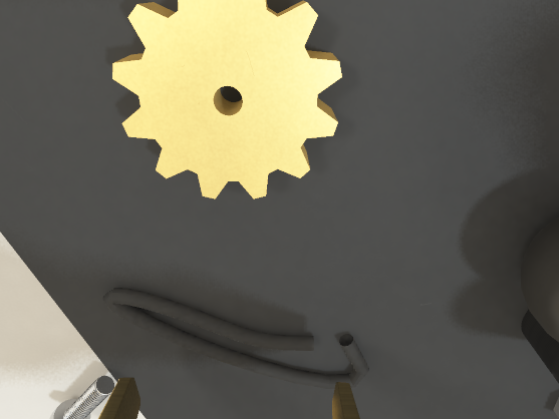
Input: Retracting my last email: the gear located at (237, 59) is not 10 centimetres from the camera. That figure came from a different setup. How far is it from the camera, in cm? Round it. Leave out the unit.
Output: 8
